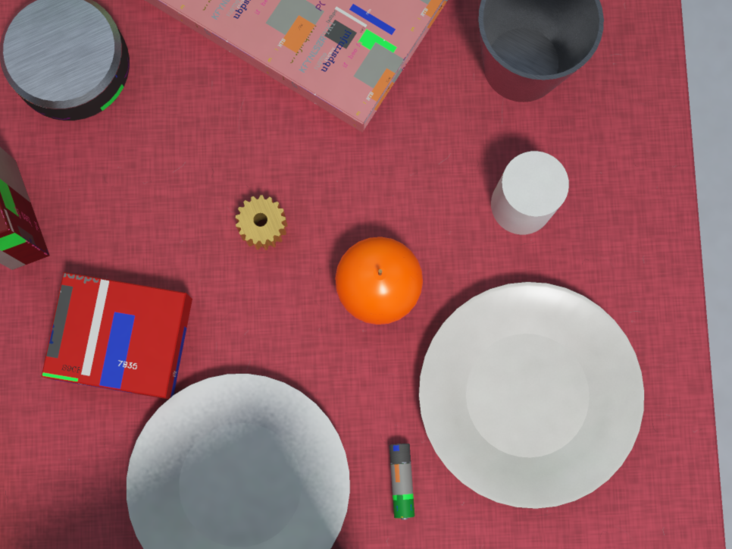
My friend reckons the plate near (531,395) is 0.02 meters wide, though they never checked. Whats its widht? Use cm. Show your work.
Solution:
Depth ≈ 71.4 cm
Opposite edges: (432, 445), (630, 345)
Size in pixels = sqrt((630 - 432)^2 + (445 - 345)^2) = 222 px
Focal length ≈ 1040 px
Physical size = depth * size in pixels / focal length = 71.4 * 222 / 1040 = 15.2 cm
